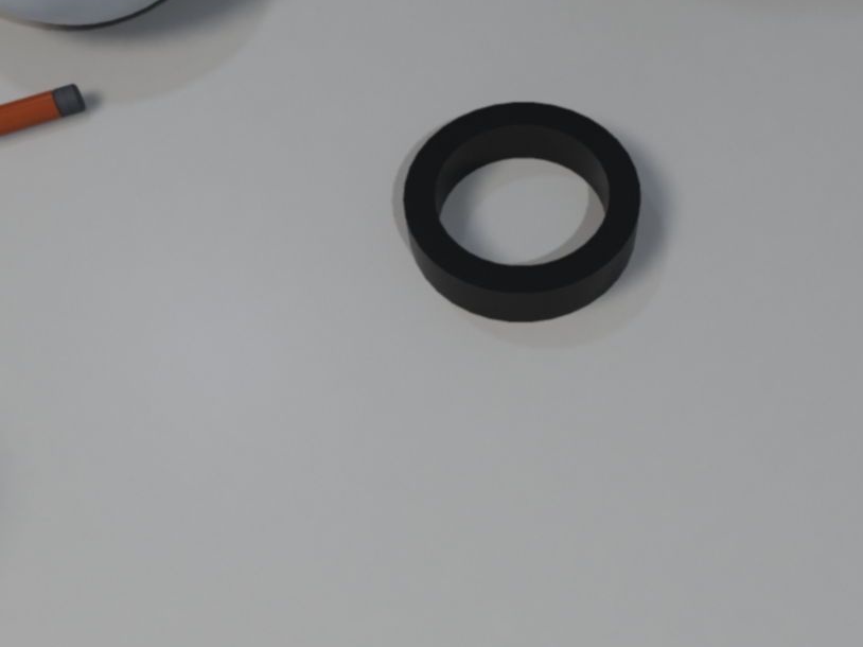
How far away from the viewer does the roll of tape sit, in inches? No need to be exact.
19 in
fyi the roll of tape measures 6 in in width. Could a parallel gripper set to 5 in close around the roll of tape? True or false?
False
